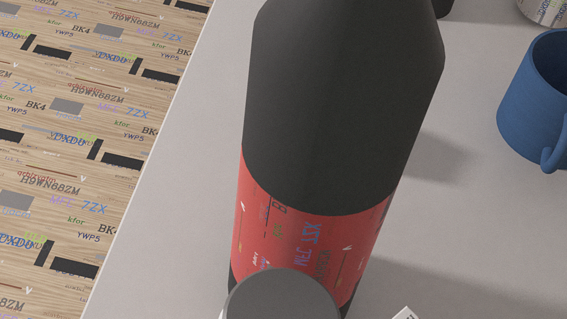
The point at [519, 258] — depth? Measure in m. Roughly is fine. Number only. 0.54
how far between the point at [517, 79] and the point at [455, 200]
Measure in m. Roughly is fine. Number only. 0.12
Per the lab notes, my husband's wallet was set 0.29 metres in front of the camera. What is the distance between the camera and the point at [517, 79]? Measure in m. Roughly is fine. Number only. 0.58
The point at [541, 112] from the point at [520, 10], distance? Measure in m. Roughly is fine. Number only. 0.21
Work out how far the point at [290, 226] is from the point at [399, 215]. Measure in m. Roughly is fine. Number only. 0.2
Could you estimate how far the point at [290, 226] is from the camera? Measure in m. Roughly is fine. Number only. 0.36
